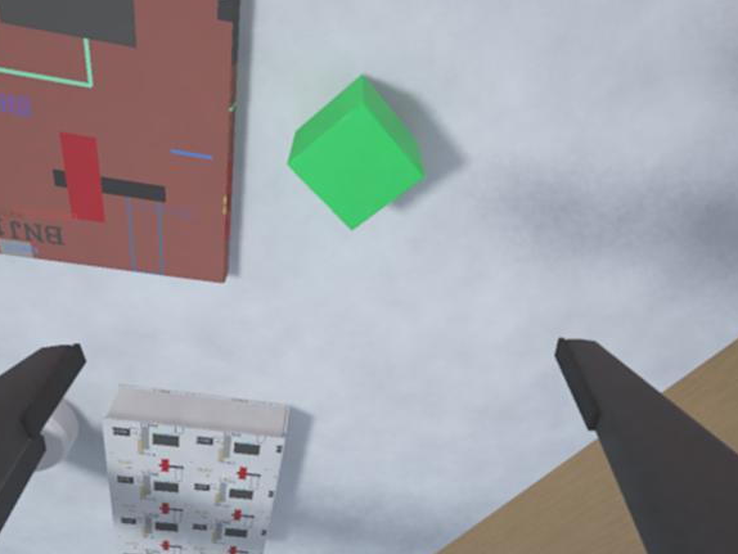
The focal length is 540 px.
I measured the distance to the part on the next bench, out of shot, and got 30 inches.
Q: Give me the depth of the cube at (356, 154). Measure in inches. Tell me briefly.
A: 9.9 inches or so.
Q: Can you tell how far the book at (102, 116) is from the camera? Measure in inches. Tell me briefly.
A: I'd estimate 10.8 inches.
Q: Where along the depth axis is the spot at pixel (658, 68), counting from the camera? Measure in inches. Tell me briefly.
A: It's 10.9 inches away.
